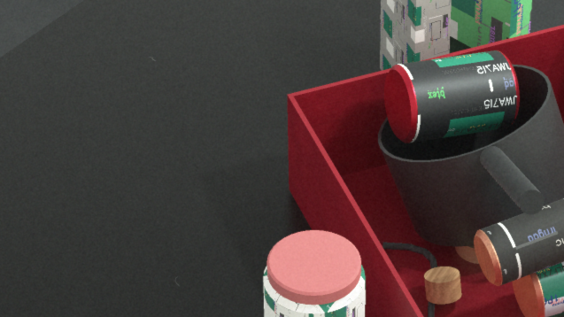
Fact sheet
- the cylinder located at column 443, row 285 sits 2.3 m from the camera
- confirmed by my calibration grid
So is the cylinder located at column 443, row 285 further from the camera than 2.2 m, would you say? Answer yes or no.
Yes.
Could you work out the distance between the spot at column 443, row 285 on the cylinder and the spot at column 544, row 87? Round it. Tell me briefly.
Straight line: 0.2 m.
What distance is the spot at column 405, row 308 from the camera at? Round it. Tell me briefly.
Depth: 2.2 m.
